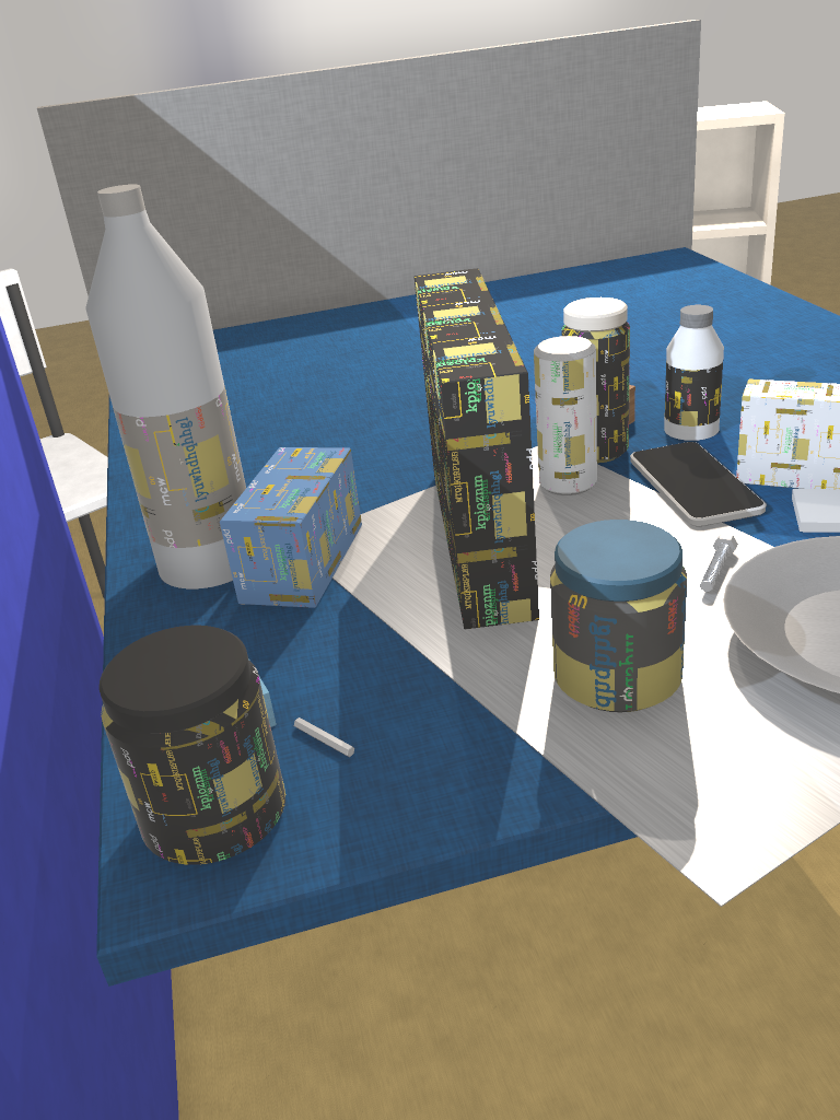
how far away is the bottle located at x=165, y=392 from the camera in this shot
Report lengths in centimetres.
74.2 cm
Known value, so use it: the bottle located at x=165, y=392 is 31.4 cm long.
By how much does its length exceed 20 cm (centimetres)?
11.4 cm
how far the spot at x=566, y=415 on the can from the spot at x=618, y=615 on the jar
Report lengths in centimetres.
30.5 cm
